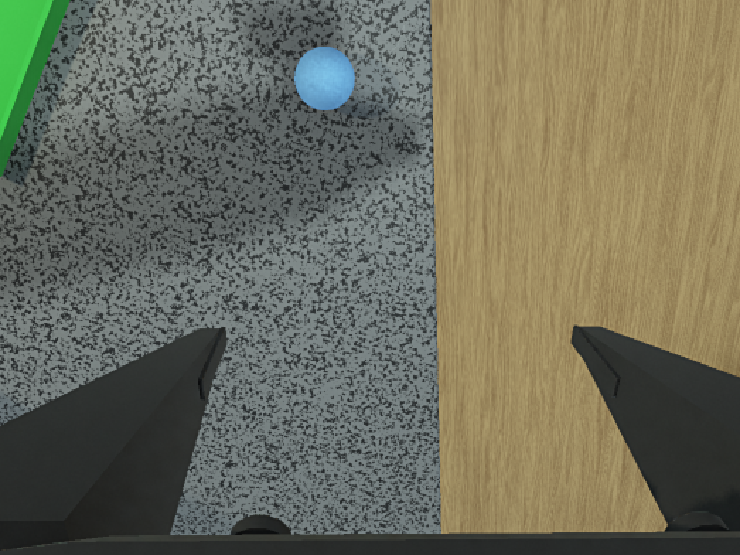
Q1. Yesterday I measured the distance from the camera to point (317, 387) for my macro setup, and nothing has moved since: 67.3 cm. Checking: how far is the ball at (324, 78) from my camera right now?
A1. ~48.8 cm

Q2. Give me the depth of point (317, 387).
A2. 67.3 cm

